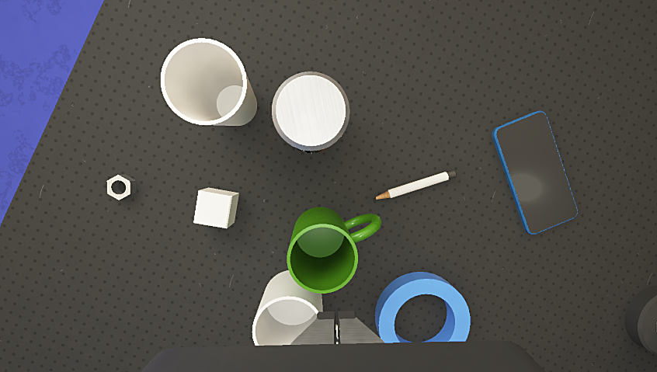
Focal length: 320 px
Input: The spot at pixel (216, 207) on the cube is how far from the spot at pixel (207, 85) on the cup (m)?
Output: 0.13 m
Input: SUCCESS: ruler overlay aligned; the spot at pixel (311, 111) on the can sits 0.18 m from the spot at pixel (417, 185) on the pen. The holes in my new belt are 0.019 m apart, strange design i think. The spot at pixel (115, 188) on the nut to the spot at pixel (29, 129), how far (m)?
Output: 0.87 m
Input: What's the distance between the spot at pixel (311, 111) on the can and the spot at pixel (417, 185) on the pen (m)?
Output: 0.18 m
